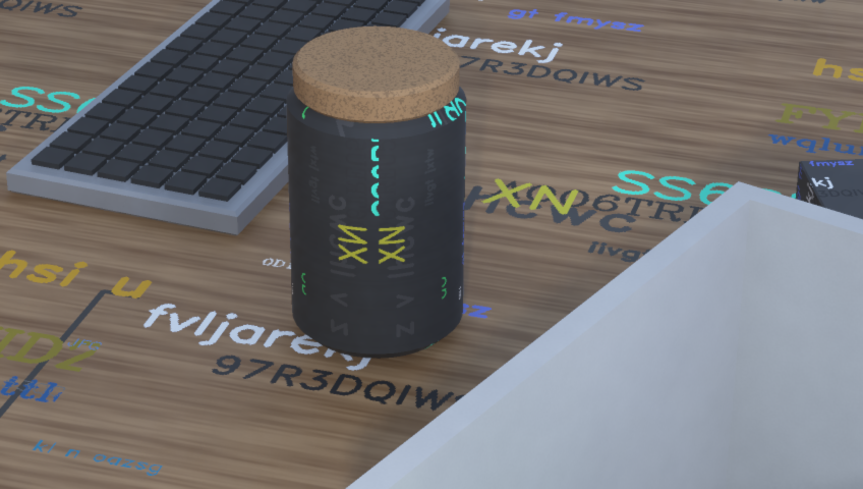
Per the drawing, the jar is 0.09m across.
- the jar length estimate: 0.17m.
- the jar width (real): 0.09m.
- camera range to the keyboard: 1.38m.
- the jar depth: 1.12m.
